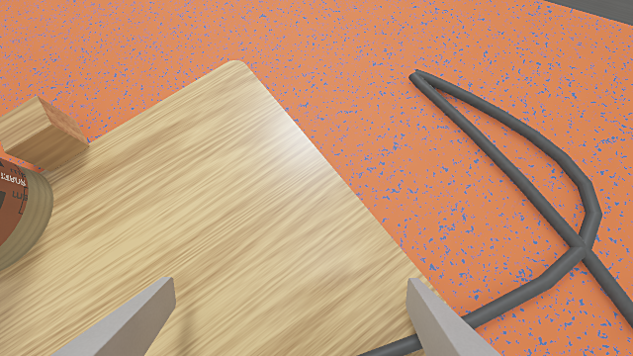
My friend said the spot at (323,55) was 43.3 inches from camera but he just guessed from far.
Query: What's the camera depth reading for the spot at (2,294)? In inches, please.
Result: about 5.9 inches
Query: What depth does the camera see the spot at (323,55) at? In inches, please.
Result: about 7.7 inches
